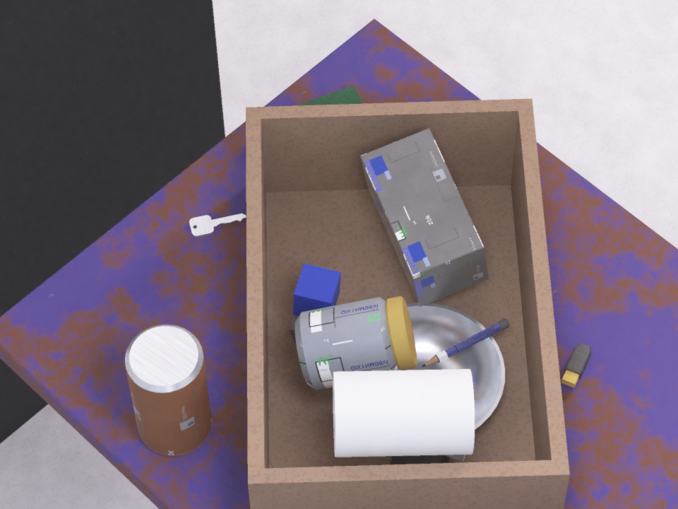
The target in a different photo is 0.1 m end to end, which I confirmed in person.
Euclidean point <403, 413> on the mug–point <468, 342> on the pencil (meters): 0.19
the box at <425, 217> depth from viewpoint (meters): 1.81
